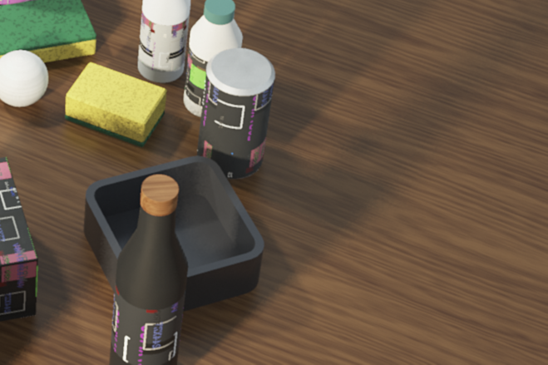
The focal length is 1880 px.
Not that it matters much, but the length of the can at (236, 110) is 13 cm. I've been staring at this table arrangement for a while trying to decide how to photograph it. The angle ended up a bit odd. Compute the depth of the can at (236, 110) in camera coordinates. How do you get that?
Real size = 13.0 cm (as stated)
Endpoints: (225, 176), (244, 48)
Size in the image = sqrt((244 - 225)^2 + (176 - 48)^2) = 129 px
Distance = focal length * real size / size in the image = 1880 * 13.0 / 129 = 189.5 cm
